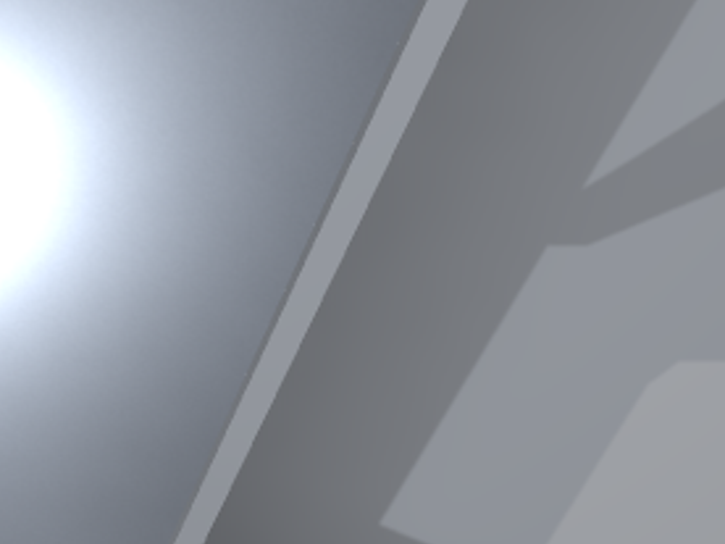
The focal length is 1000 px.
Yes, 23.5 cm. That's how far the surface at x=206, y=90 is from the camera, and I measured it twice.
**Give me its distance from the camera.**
Depth: 23.5 cm.

